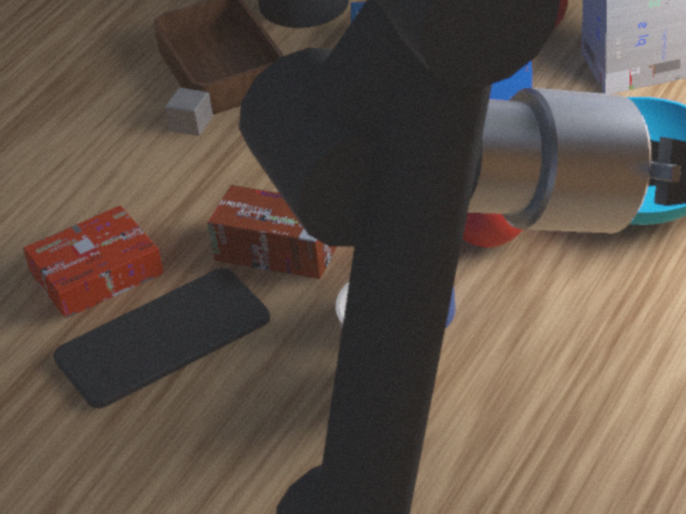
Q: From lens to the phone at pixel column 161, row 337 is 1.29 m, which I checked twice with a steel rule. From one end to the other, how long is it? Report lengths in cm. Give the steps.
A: Depth = 129.0 cm (as stated)
Edges: (71, 381), (251, 292)
Size in pixels = √((251 − 71)² + (381 − 292)²) = 201 px
Focal length ≈ 1750 px
Real size = depth × size in pixels ÷ focal length = 129.0 × 201 ÷ 1750 = 14.8 cm
